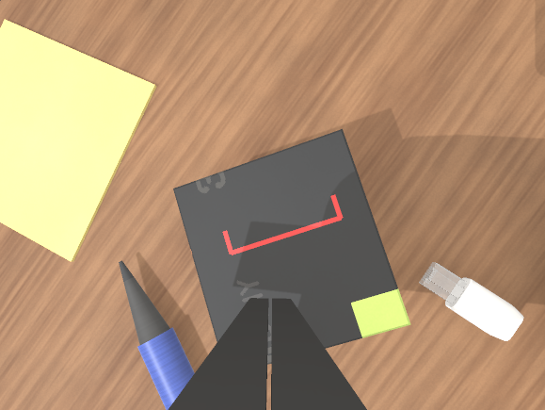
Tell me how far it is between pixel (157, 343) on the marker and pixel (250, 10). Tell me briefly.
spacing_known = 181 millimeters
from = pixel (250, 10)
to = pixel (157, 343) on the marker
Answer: It's 181 millimeters.
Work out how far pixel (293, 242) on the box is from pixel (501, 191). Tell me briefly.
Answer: Straight line: 110 millimeters.
